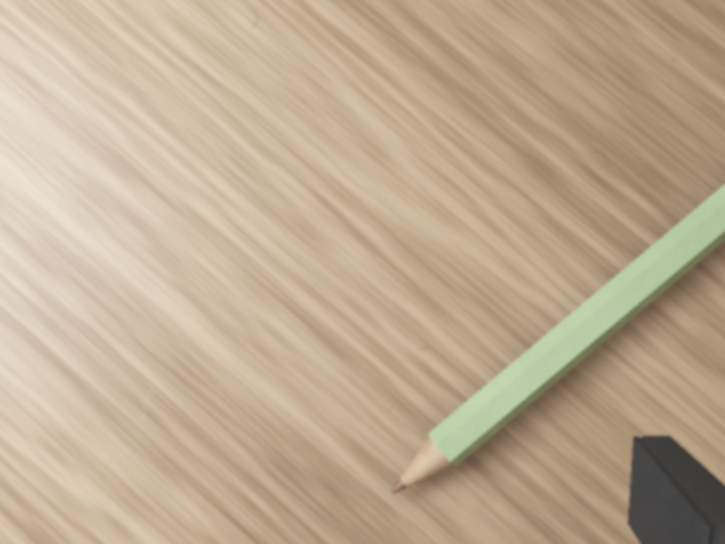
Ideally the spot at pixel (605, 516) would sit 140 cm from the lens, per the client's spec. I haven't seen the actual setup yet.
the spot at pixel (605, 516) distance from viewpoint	20 cm
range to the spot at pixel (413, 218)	21 cm
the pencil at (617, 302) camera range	20 cm
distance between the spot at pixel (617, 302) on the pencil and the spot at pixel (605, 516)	5 cm
